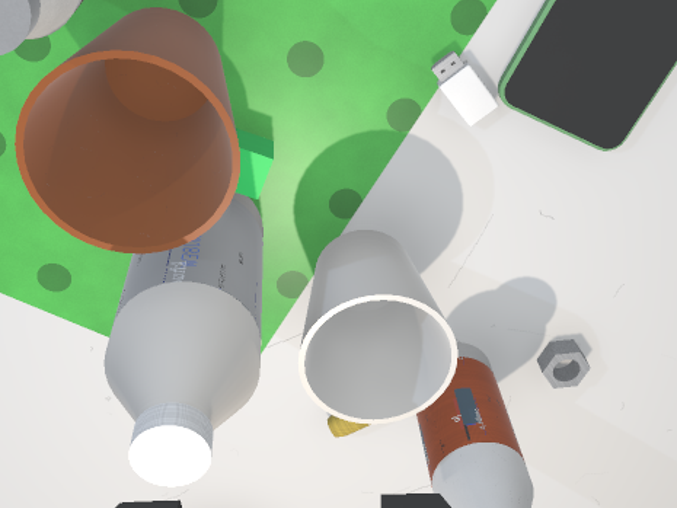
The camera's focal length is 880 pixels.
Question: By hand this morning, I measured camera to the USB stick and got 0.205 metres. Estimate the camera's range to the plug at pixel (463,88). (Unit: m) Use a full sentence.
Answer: The z-distance from the camera to the plug at pixel (463,88) is 0.437 metres.

